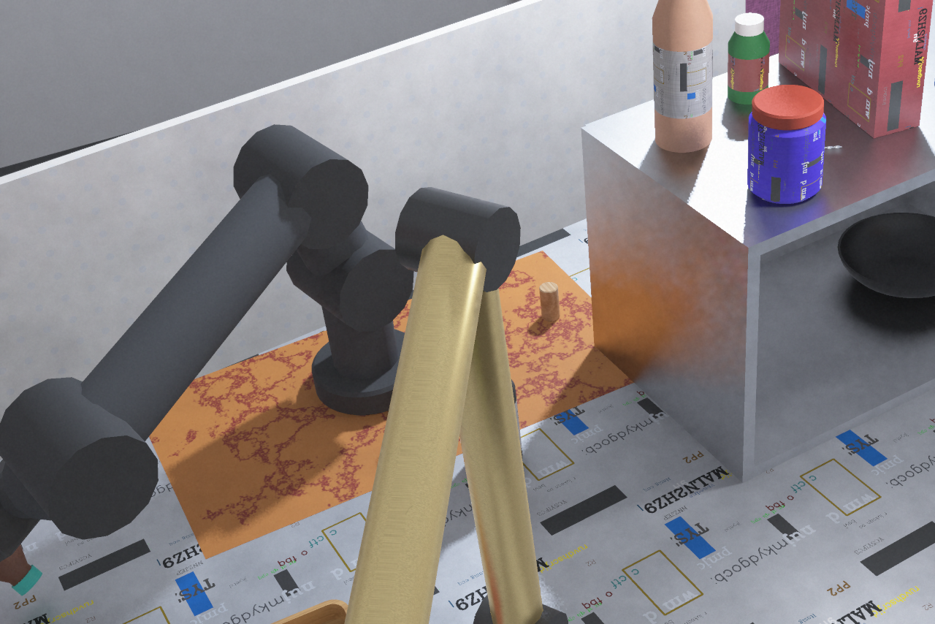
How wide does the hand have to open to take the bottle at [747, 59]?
In reality, the bottle at [747, 59] is 0.04 m wide.
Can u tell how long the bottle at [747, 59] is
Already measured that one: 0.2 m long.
The true length of the bottle at [747, 59], not its pixel size, is 0.2 m.
